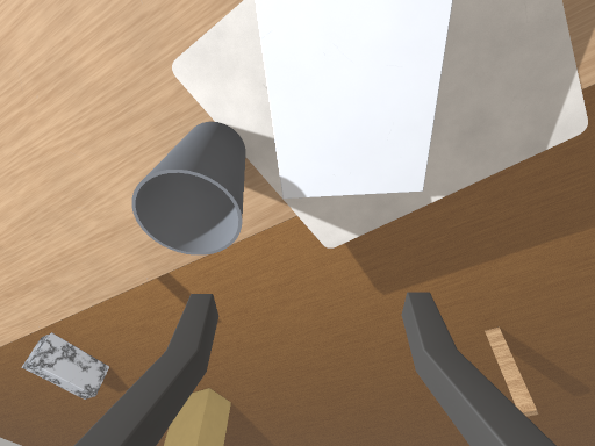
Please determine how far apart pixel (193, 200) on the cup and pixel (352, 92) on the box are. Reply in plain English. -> ~0.193 m
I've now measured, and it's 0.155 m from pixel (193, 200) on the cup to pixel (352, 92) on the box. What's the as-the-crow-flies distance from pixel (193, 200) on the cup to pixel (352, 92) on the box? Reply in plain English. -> From what you told me, 0.155 m.
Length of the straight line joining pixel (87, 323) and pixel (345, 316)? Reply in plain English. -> It comes to 1.274 m.
